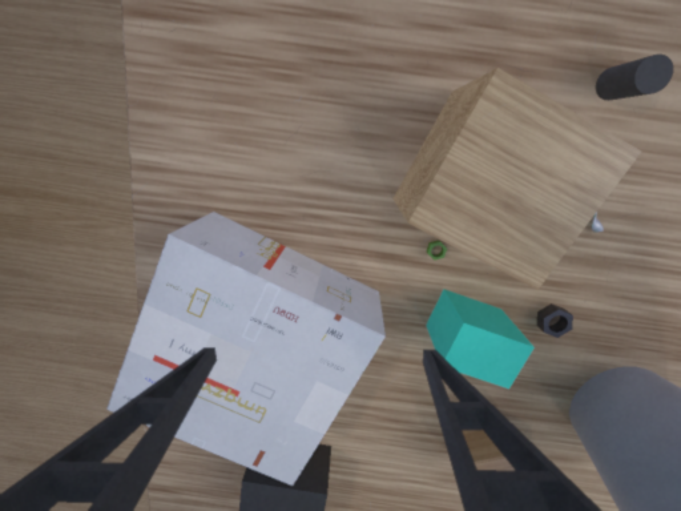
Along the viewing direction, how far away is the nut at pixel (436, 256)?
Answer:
About 20 centimetres.
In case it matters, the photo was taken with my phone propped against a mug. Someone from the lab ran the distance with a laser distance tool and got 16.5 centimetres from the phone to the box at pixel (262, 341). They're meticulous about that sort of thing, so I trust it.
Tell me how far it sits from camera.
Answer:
It's 16.5 centimetres, as stated.
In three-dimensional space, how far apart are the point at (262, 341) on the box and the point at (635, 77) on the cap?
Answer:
19.7 centimetres
